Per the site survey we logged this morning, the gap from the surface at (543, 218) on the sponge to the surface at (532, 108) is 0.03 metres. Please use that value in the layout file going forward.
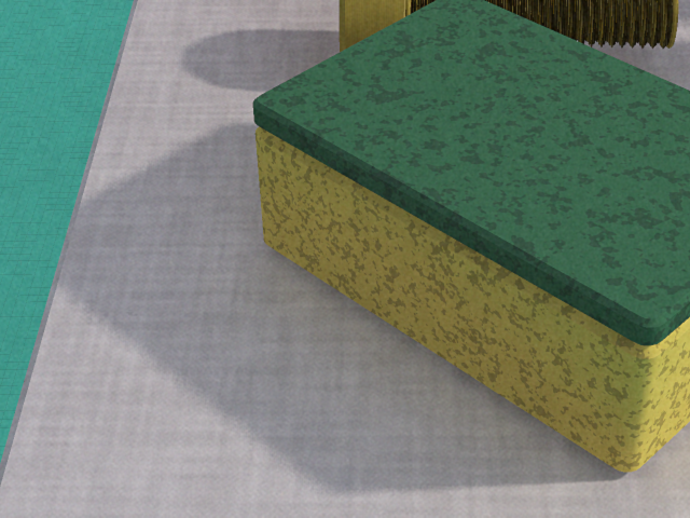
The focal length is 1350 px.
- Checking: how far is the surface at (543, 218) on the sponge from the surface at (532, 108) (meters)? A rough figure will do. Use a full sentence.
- The 3D distance between the surface at (543, 218) on the sponge and the surface at (532, 108) comes to 0.03 metres.
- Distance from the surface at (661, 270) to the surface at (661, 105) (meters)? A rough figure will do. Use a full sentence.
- Taking depth into account, the surface at (661, 105) and the surface at (661, 270) are 0.04 metres apart.
